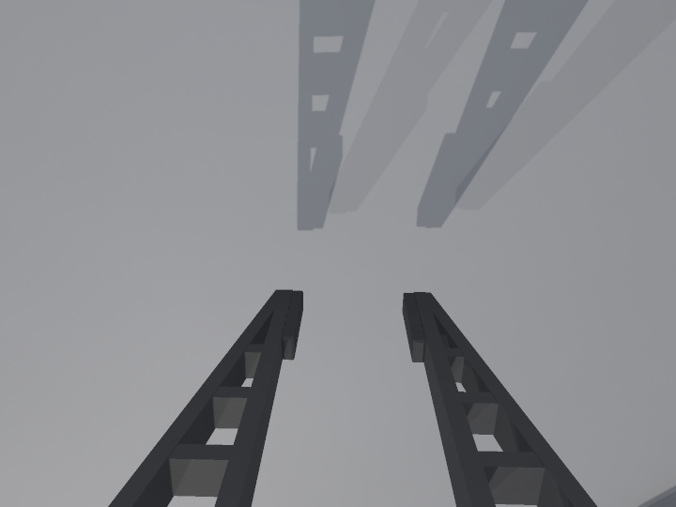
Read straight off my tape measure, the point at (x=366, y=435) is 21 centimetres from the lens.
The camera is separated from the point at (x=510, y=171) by 17.2 centimetres.
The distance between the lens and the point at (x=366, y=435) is 21 centimetres.
